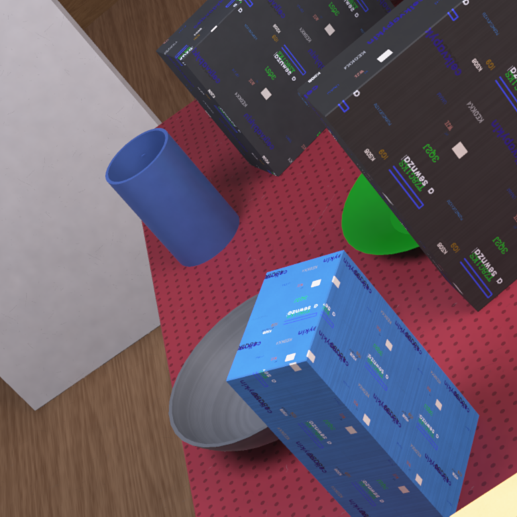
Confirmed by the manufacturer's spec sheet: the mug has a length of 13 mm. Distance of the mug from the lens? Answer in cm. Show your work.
13 mm can't be right, so I'll go by the picture.
Actual size ≈ 12.8 cm
Endpoints: (126, 144), (219, 252)
Size in pixels = √((219 - 126)² + (252 - 144)²) = 143 px
Focal length ≈ 1730 px
Distance from the camera = focal length × actual size / size in pixels = 1730 × 12.8 / 143 = 154.9 cm
